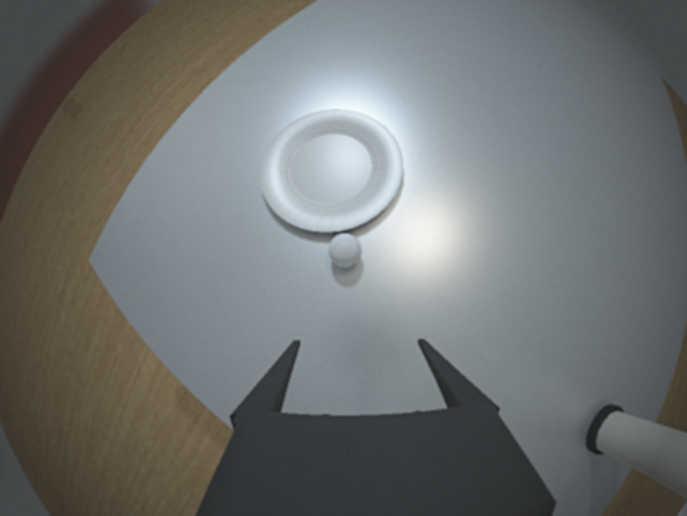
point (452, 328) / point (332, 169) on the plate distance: 0.265 meters.
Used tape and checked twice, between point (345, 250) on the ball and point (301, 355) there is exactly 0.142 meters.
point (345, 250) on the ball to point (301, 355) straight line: 0.142 meters.
